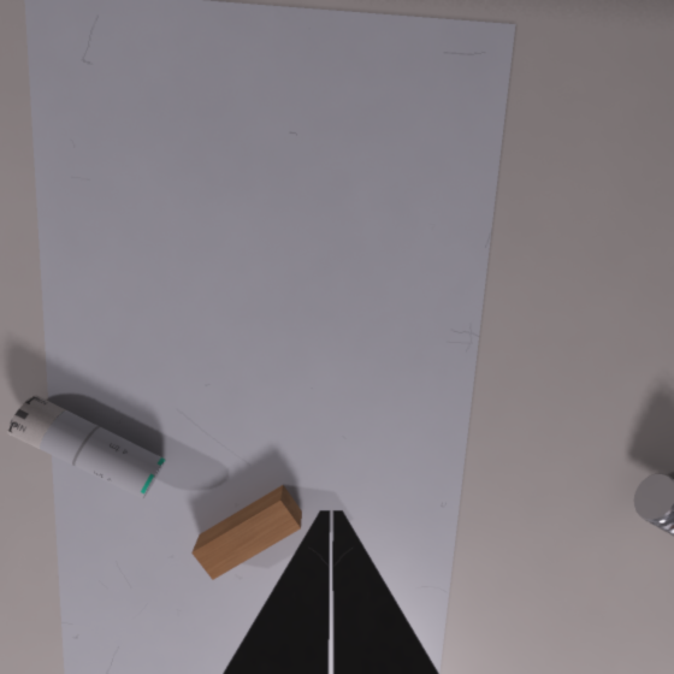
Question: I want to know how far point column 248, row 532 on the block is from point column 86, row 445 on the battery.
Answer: 8.9 centimeters

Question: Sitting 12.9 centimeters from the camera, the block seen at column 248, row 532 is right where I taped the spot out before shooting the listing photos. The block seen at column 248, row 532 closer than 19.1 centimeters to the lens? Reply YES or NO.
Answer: YES

